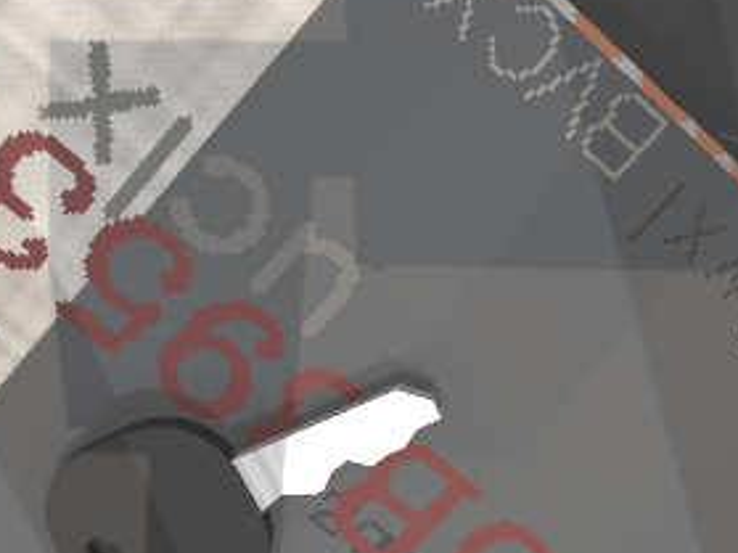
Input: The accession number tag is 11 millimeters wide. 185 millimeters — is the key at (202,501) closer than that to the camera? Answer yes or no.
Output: Yes
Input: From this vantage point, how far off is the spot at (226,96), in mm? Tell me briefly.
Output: Relative to the camera, the spot at (226,96) sits at a depth of 150 millimeters.
